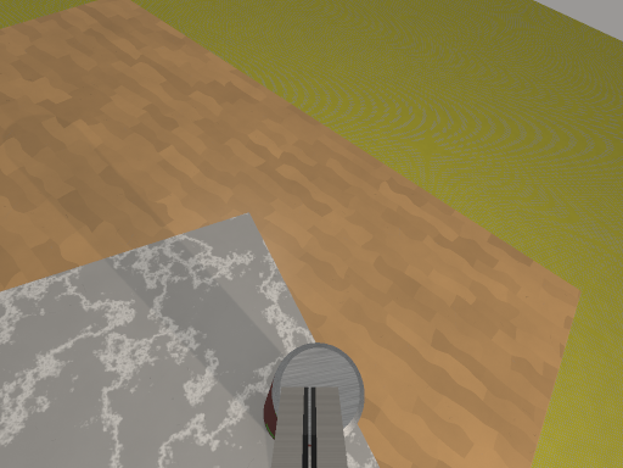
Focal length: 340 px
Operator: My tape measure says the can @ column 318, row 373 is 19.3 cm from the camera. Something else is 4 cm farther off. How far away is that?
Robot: 23.3 cm
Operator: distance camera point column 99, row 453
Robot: 26.4 cm
